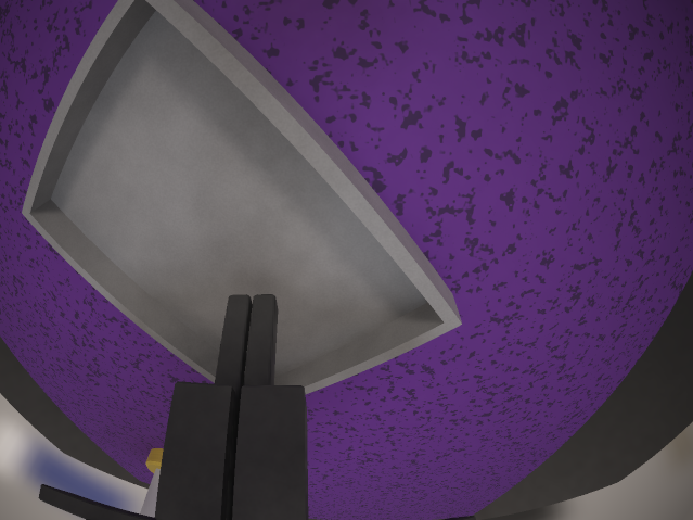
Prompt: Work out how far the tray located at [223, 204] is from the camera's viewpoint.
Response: 4.4 inches

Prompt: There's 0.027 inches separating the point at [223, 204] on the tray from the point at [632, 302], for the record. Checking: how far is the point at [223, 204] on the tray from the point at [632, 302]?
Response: I think there's been a mix-up: it looks like 8.4 inches, not 0.027 inches.

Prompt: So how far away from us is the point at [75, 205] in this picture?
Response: 4.4 inches

